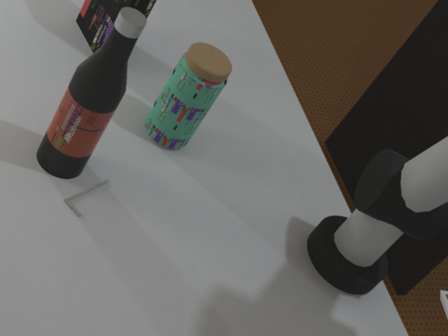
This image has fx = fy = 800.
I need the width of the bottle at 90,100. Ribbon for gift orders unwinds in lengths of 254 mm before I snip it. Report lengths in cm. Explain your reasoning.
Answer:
Depth ~ 88.9 cm
Edges: (71, 81), (118, 104)
Apparent size = sqrt((118 - 71)**2 + (104 - 81)**2) = 52 px
Actual size = depth * apparent size / focal length = 88.9 * 52 / 800 = 5.8 cm
